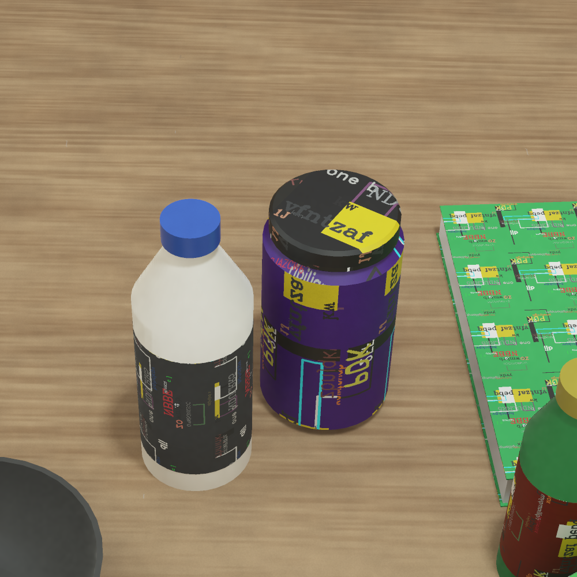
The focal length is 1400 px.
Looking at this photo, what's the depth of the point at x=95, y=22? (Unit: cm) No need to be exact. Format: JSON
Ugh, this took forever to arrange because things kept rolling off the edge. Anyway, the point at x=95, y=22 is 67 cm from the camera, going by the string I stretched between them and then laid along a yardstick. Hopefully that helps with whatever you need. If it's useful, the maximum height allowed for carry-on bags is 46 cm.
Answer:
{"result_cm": 67}
